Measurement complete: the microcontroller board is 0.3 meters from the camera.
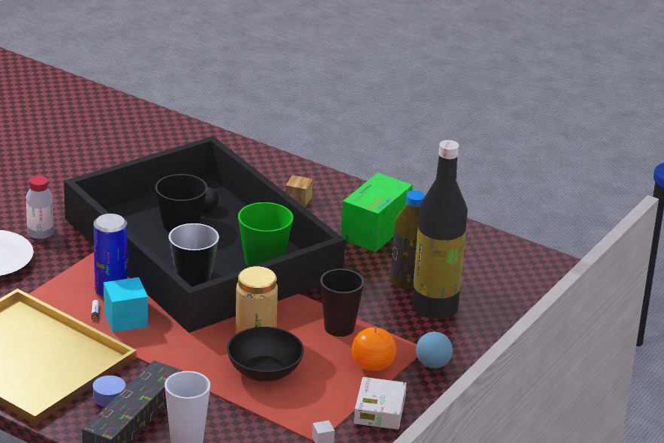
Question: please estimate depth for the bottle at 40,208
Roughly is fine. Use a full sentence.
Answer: Relative to the camera, the bottle at 40,208 sits at a depth of 3.3 meters.

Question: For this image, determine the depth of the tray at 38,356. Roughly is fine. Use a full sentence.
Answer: The tray at 38,356 has a depth from the camera of 3.1 meters.

